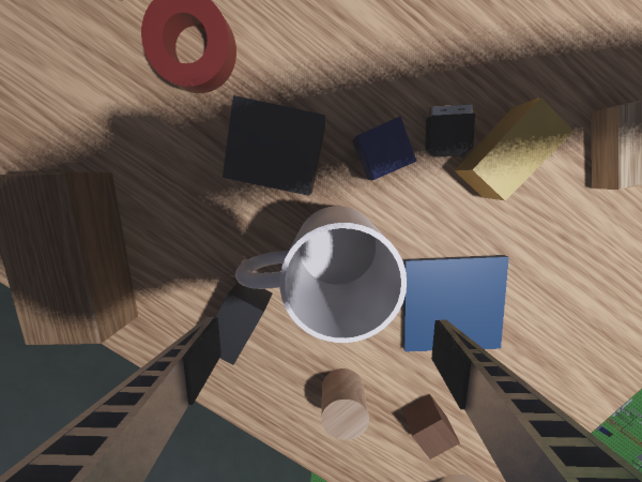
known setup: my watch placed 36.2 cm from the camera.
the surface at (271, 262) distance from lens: 23.1 cm
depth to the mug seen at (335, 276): 25.8 cm
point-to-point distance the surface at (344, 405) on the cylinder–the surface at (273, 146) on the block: 21.1 cm
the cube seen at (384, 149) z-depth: 20.7 cm
